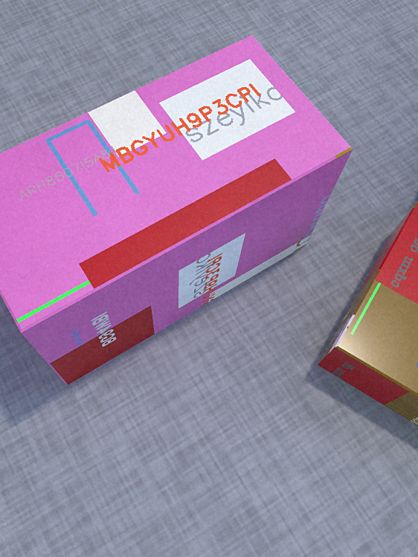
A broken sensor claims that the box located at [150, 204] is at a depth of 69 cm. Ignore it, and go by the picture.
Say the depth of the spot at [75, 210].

18.8 cm

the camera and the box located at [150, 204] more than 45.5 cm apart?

no

